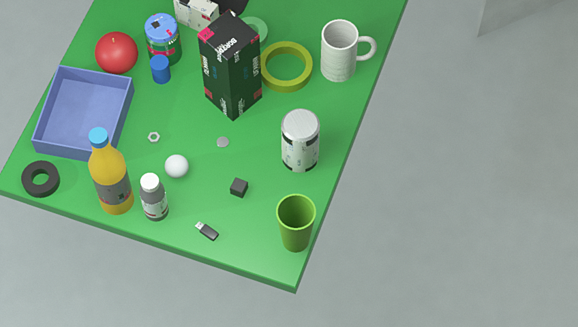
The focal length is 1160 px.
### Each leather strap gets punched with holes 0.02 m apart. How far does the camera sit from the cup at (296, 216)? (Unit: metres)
About 1.98 m.

